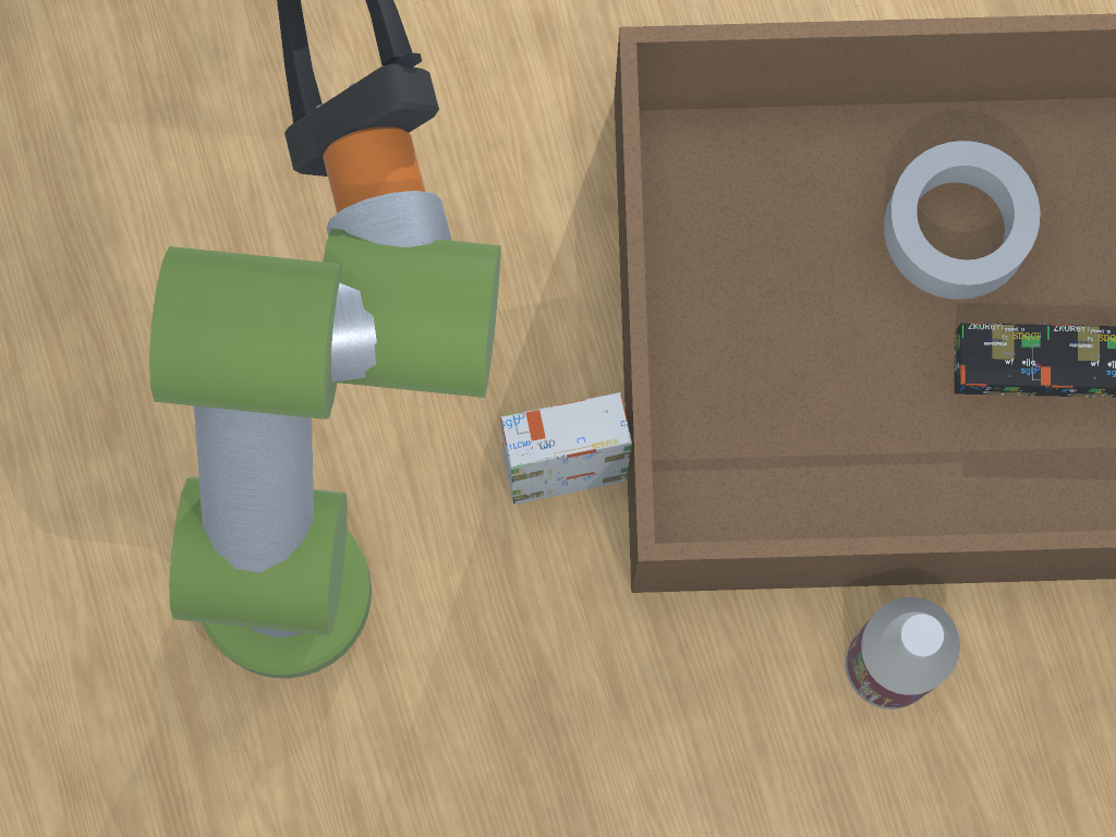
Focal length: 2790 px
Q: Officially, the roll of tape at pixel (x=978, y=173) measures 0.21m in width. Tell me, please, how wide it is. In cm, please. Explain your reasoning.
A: Physical size ≈ 21.0 cm (your figure)
Answer: 21.0 cm
